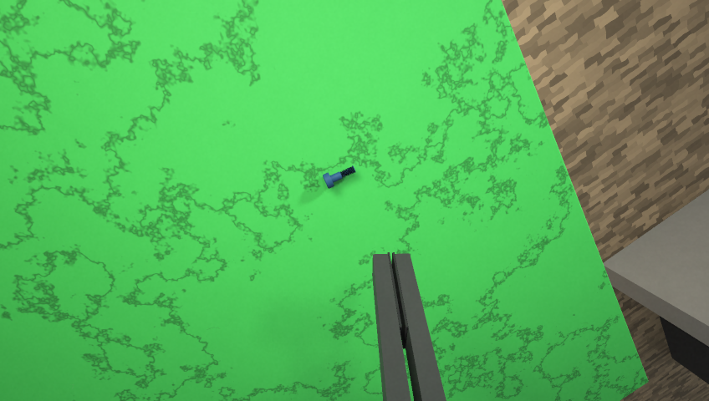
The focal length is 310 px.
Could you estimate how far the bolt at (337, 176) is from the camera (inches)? About 8.9 inches
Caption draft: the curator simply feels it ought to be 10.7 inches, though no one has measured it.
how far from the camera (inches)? About 8.9 inches
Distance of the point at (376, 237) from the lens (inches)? About 10.3 inches
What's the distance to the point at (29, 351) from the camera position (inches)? About 9.3 inches
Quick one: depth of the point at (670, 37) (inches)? About 45.5 inches
